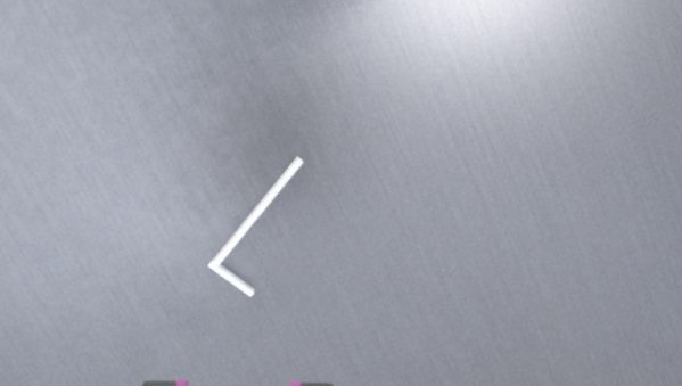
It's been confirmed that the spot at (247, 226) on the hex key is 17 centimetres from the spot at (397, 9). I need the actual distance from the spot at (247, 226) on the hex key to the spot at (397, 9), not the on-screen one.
17 centimetres
